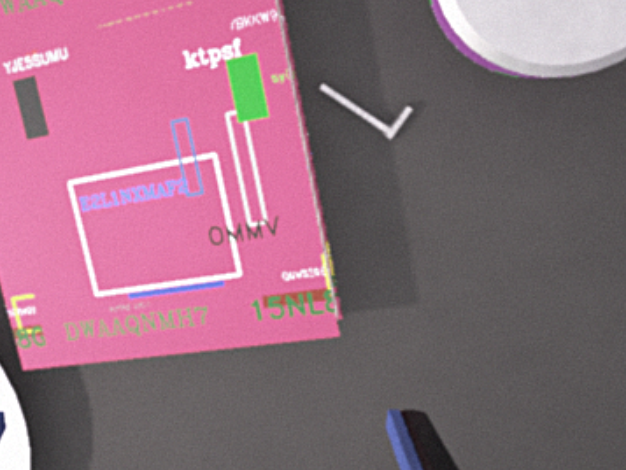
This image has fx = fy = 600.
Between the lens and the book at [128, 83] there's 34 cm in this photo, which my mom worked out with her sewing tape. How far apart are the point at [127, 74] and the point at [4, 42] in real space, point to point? Approximately 8 cm.
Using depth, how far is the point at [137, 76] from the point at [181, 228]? Approximately 9 cm.
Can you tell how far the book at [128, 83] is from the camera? 34 cm.
